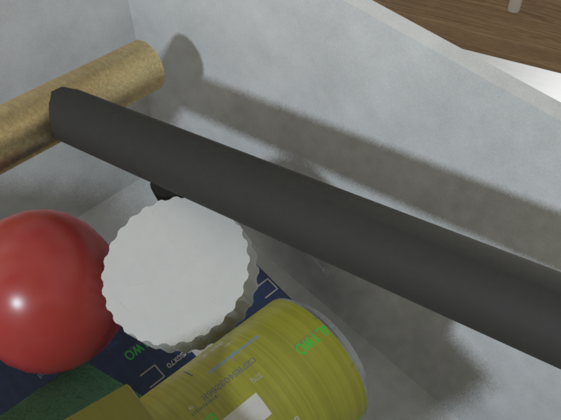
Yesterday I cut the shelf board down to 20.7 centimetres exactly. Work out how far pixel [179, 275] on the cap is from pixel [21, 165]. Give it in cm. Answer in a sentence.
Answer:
The 3D distance between pixel [179, 275] on the cap and pixel [21, 165] comes to 20.9 centimetres.
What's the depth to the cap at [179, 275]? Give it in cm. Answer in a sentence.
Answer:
The distance from the camera to the cap at [179, 275] is 27.7 centimetres.
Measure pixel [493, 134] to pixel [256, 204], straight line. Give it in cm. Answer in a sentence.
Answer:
As the crow flies, pixel [493, 134] to pixel [256, 204] is 9.1 centimetres.
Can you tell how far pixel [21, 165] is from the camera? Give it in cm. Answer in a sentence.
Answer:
Measured from the camera, pixel [21, 165] is 44.1 centimetres away.
